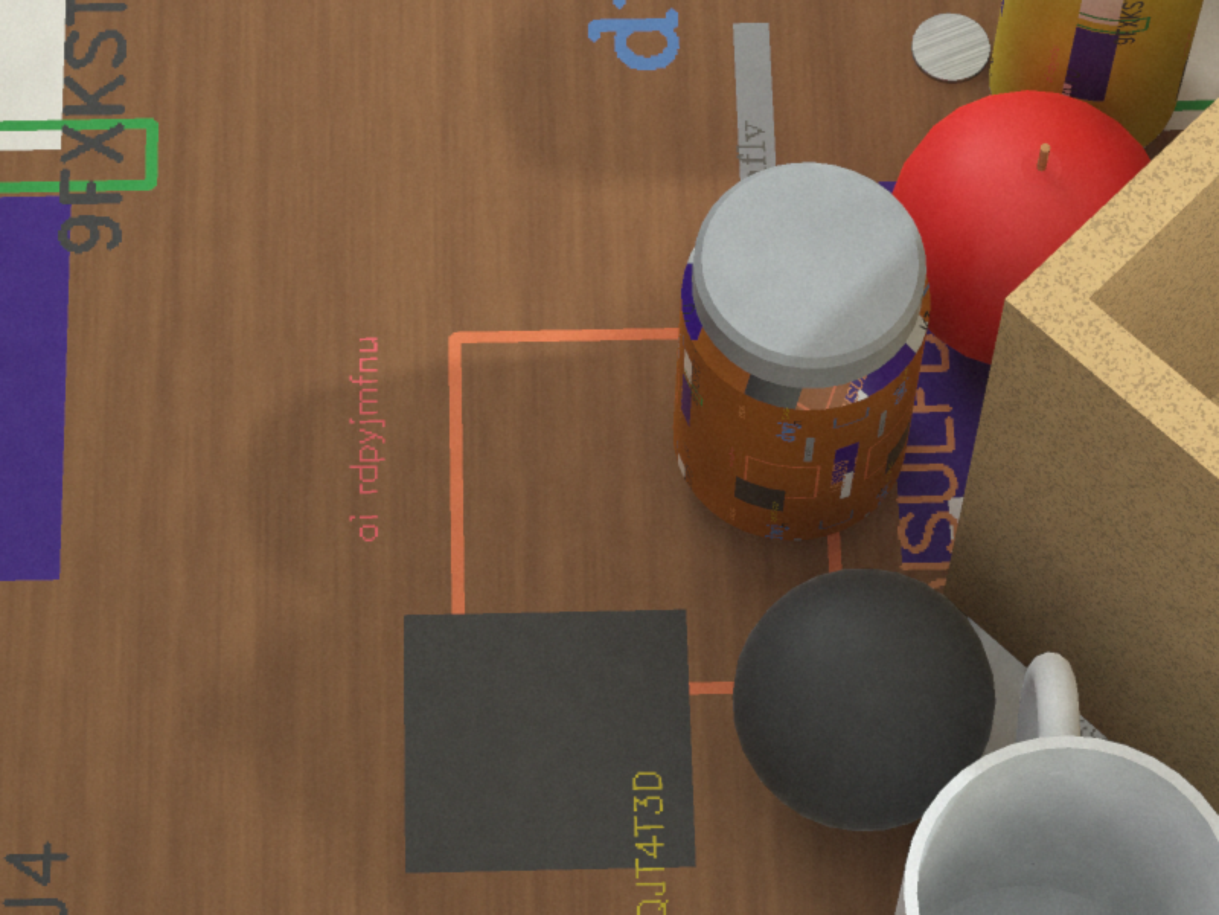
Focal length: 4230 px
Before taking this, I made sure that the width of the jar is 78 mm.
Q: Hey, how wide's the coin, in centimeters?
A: 2.8
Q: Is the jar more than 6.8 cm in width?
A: yes
